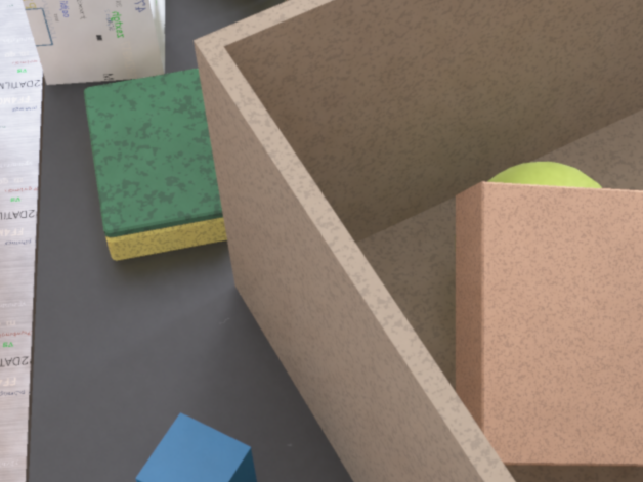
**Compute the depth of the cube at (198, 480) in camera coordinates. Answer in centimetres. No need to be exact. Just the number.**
64

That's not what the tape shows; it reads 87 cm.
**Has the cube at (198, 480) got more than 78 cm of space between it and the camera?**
yes

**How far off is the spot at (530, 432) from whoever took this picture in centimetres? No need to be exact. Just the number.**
82

